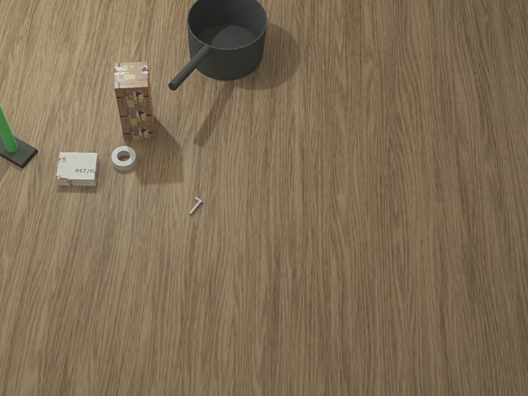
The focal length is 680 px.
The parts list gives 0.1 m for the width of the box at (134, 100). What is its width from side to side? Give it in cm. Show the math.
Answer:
True size ≈ 10.0 cm (as stated)
So the width is 10.0 cm.
